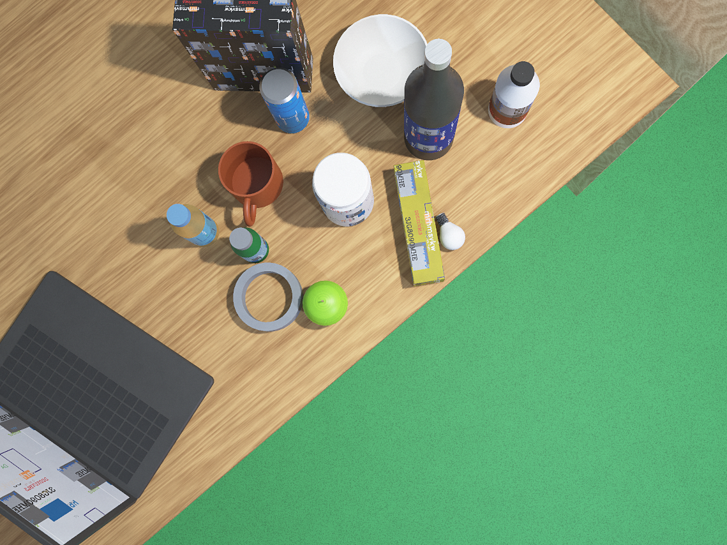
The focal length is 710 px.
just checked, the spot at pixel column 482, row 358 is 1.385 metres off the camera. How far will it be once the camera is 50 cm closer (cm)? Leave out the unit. 88.5
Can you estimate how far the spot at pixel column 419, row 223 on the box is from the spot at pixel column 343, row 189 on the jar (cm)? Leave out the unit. 10.7
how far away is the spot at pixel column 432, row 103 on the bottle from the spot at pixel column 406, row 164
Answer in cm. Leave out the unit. 13.3
